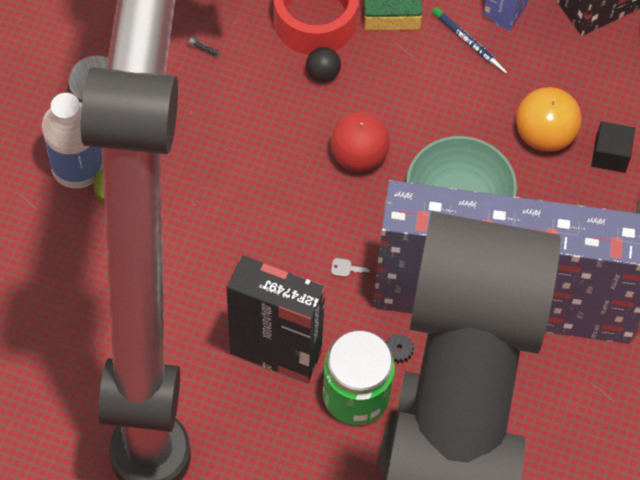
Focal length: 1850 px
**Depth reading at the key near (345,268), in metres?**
2 metres

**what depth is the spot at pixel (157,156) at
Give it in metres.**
1.49 metres

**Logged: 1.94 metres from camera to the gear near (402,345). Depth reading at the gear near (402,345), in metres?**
1.94 metres

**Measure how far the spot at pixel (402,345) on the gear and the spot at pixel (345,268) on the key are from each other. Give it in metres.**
0.11 metres

